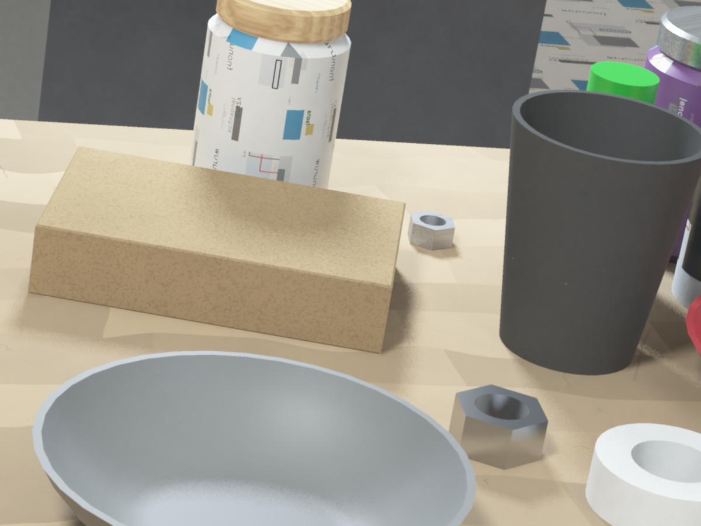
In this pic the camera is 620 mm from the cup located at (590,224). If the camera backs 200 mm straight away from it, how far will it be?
820 mm
